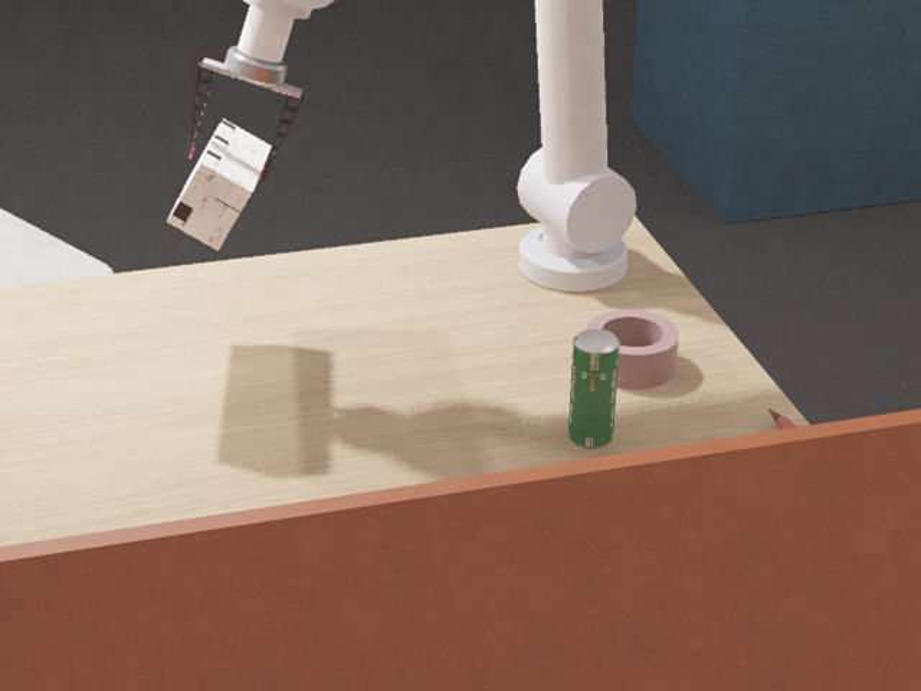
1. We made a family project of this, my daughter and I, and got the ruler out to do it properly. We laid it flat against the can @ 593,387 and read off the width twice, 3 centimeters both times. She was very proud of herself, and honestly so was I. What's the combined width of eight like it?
24 centimeters.
